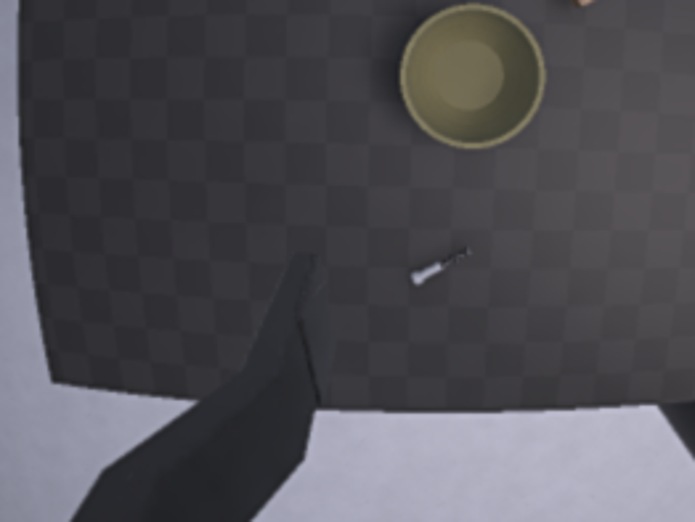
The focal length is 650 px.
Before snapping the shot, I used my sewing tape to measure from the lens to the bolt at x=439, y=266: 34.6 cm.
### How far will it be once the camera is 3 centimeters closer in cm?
31.6 centimeters.

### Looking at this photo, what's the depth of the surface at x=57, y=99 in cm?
About 34.6 centimeters.

